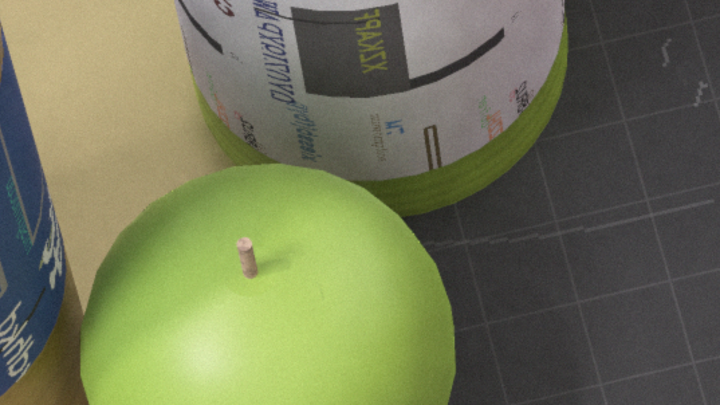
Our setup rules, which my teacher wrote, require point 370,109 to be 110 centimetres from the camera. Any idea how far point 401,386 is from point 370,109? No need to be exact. 6 centimetres
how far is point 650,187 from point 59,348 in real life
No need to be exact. 11 centimetres
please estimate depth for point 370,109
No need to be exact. 87 centimetres
